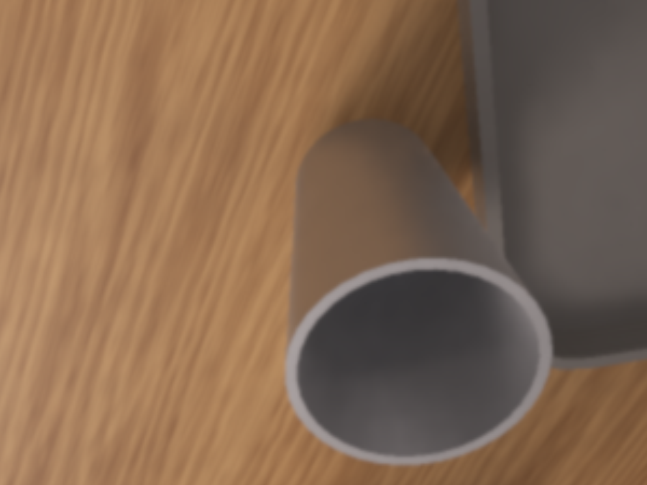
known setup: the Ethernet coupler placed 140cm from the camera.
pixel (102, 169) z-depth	33.5cm.
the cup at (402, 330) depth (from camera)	31.7cm.
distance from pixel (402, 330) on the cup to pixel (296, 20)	10.3cm.
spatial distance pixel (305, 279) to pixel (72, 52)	11.4cm.
